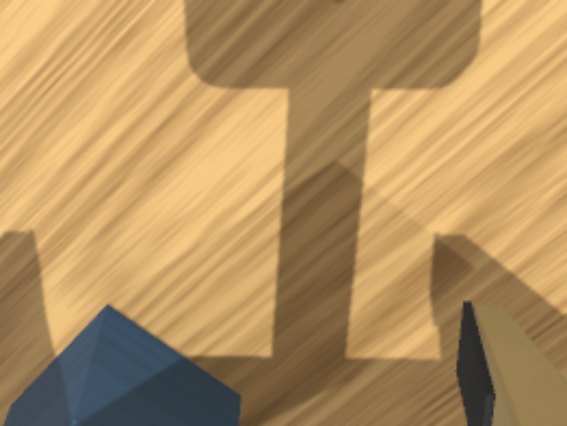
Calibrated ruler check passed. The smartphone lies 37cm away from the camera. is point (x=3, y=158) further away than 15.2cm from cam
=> Yes
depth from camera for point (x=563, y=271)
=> 21.1cm
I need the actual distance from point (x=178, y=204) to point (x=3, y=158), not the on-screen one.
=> 3.5cm
